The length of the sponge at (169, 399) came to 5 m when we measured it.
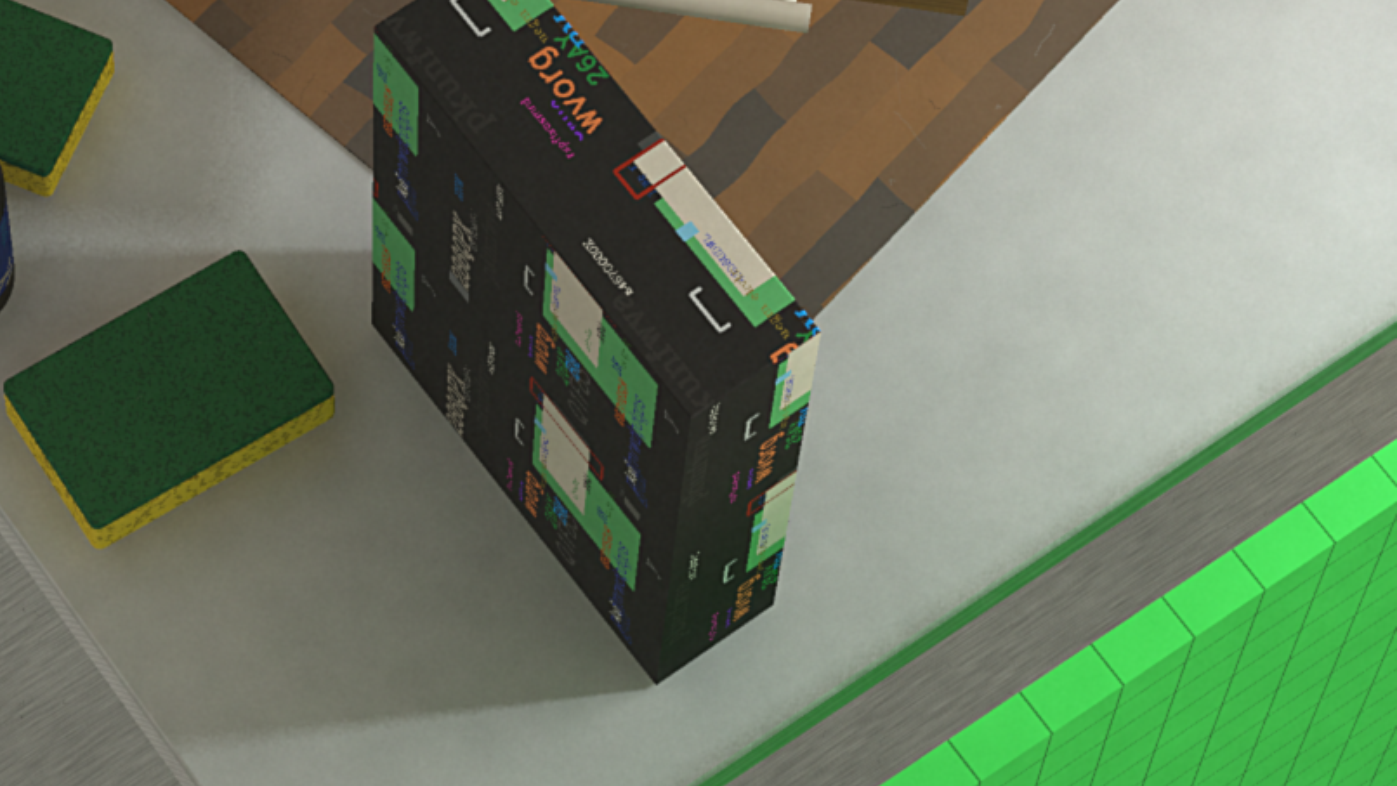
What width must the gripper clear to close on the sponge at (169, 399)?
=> My estimate is 0.08 m.
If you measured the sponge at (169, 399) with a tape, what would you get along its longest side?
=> It looks closer to 0.12 m, so I'd double-check that 5 m.
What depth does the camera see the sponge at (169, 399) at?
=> It's about 2.51 m away.
